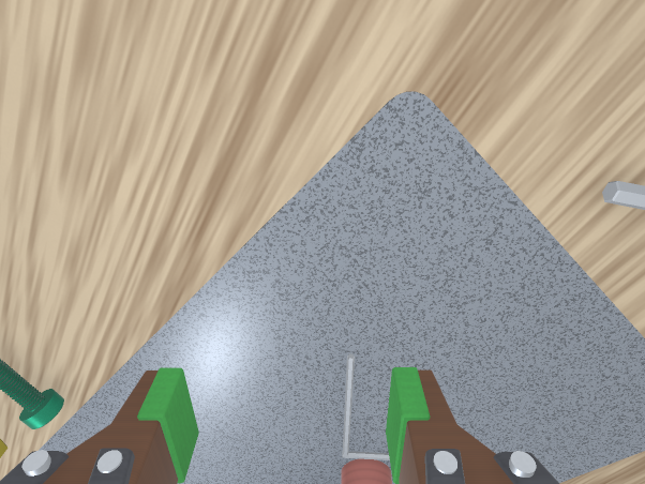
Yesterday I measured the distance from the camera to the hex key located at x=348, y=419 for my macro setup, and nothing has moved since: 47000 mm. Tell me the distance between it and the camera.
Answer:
I think there's been a mix-up: it looks like 213 mm, not 47000 mm.
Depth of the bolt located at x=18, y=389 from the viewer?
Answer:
201 mm.
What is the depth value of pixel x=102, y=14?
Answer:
122 mm.
